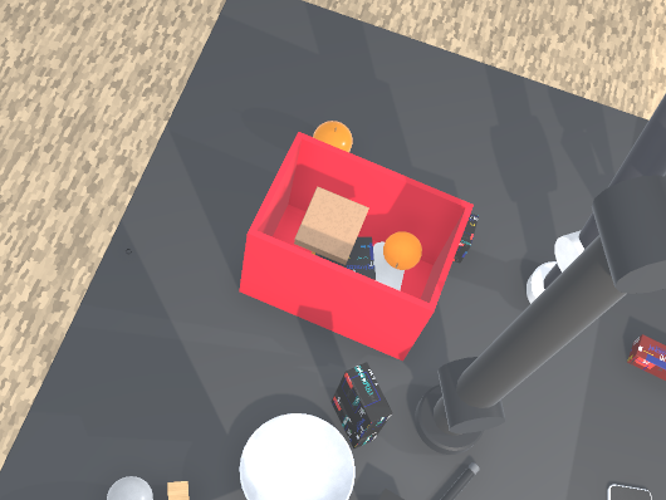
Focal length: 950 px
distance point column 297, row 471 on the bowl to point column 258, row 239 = 37.3 centimeters.
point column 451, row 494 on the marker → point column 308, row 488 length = 22.6 centimeters.
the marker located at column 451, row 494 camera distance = 149.6 centimeters.
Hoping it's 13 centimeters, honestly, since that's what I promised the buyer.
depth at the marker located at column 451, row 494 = 149.6 centimeters.
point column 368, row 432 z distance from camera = 145 centimeters.
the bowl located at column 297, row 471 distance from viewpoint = 149 centimeters.
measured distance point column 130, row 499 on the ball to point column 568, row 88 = 192.6 centimeters.
